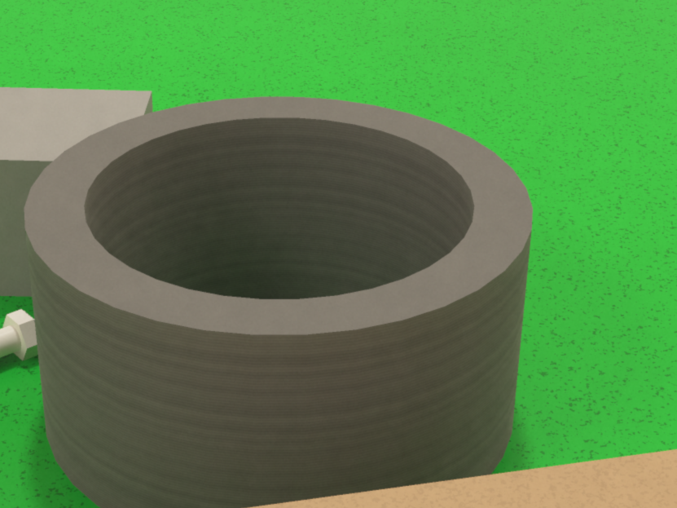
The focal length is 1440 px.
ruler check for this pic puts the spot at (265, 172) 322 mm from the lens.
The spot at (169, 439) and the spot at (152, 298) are 26 mm apart.
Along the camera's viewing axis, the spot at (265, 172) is 322 mm out.
